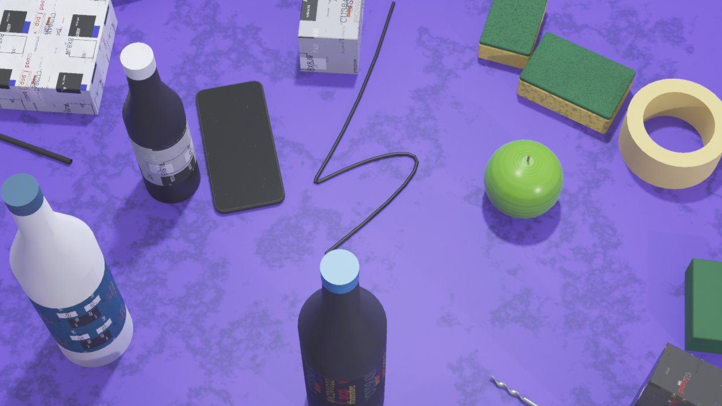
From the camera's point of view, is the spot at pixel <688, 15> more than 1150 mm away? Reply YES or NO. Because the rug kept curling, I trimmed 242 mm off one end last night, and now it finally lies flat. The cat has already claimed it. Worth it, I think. YES
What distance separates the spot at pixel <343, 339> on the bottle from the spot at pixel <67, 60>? 523 mm
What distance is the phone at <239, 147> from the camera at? 1309 mm
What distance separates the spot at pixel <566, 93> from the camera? 1307 mm
